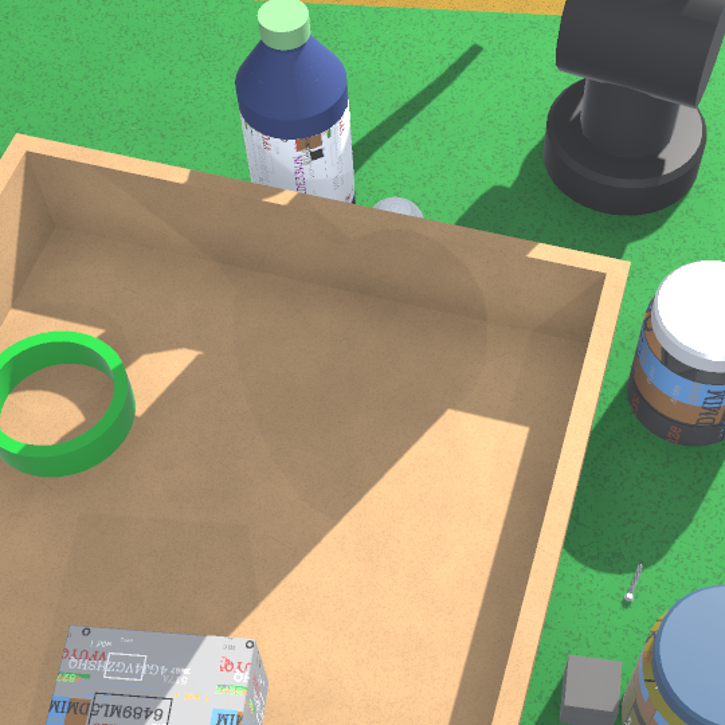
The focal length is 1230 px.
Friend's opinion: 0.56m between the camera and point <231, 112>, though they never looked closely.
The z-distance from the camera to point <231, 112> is 0.93m.
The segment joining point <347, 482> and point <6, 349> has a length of 0.23m.
